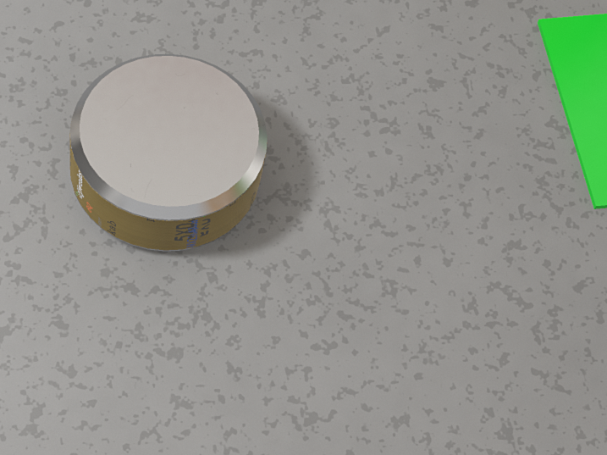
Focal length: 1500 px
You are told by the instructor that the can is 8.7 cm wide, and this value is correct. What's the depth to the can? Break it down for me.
Physical size ~ 8.7 cm (as stated)
Edges: (69, 152), (265, 152)
Size in pixels = 265 - 69 = 196 px
Depth = focal length * physical size / size in pixels = 1500 * 8.7 / 196 = 66.6 cm
